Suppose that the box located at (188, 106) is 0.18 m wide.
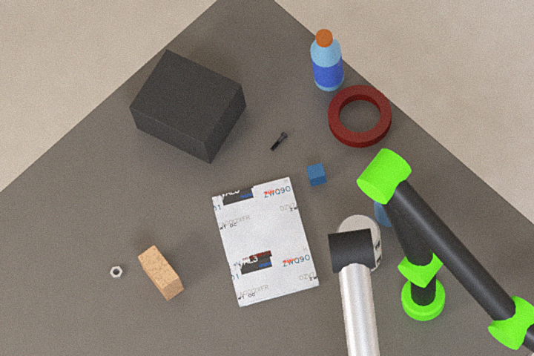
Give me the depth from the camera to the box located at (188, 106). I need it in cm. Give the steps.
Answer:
Physical size = 18.0 cm (as stated)
Opposite edges: (143, 84), (232, 127)
Size in the image = sqrt((232 - 143)^2 + (127 - 84)^2) = 99 px
Focal length ≈ 1640 px
Distance from the camera = focal length * physical size / size in the image = 1640 * 18.0 / 99 = 298.2 cm
